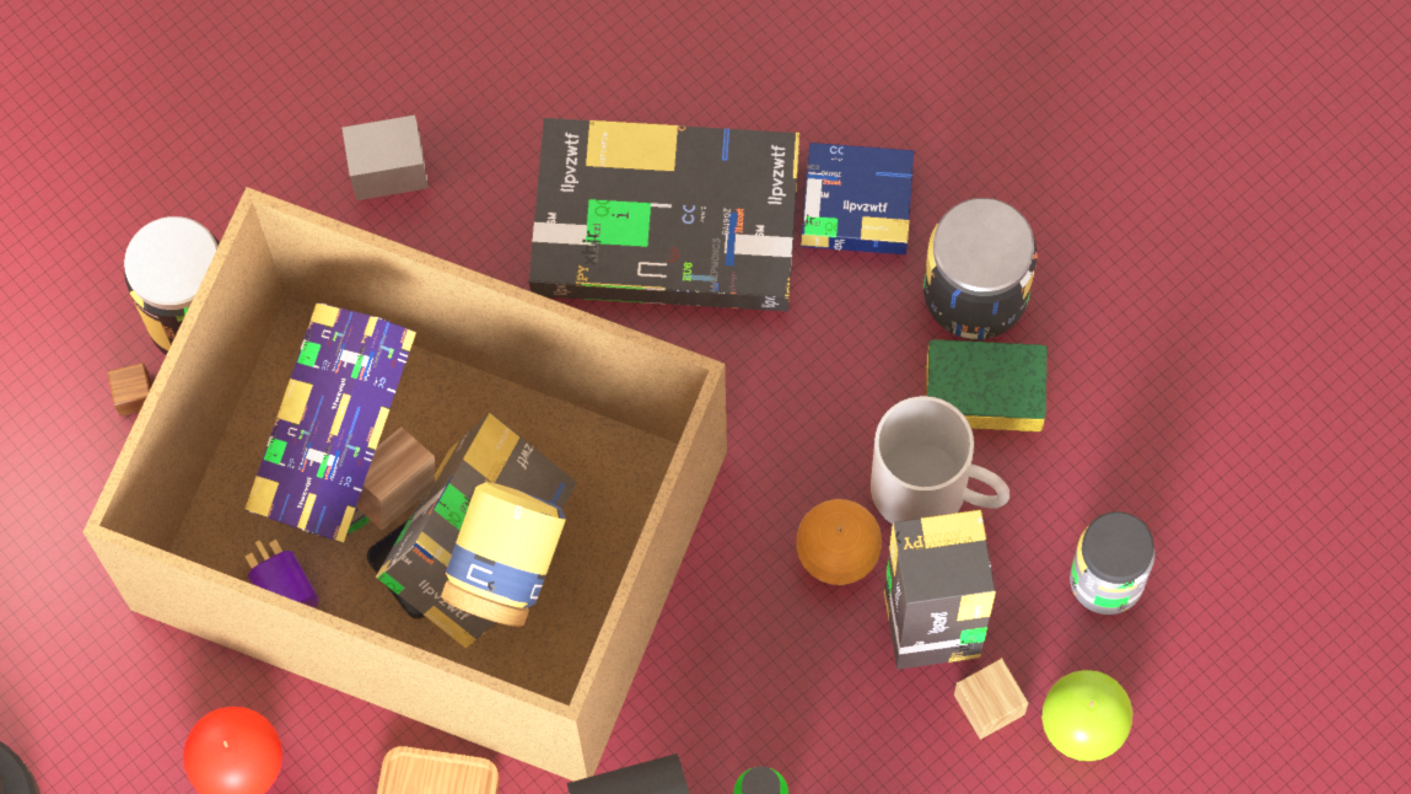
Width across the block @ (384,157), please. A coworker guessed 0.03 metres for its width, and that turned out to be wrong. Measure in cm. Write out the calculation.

Depth ≈ 297.4 cm
Edges: (347, 164), (421, 151)
Size in pixels = √((421 − 347)² + (164 − 151)²) = 75 px
Focal length ≈ 3580 px
True size = depth × size in pixels / focal length = 297.4 × 75 / 3580 = 6.2 cm
